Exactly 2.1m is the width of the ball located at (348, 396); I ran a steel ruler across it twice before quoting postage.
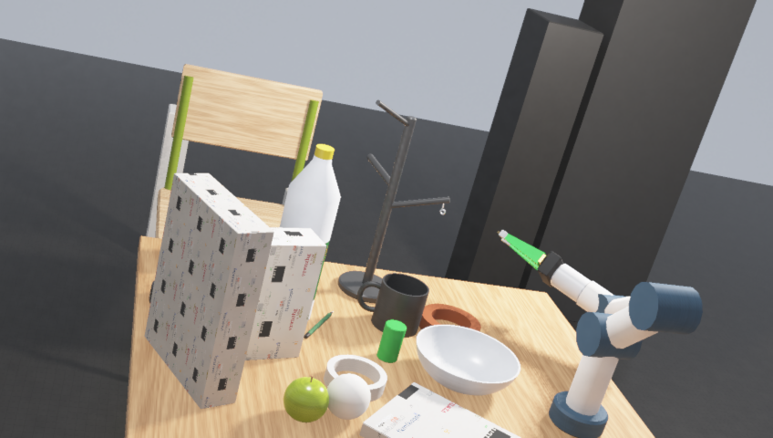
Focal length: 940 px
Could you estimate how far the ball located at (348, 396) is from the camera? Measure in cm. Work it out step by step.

2.1m can't be right, so I'll go by the picture.
Actual span ≈ 5.8 cm
Endpoints: (329, 396), (369, 396)
Span in pixels = 369 - 329 = 40 px
Depth = focal length * actual span / span in pixels = 940 * 5.8 / 40 = 136.3 cm
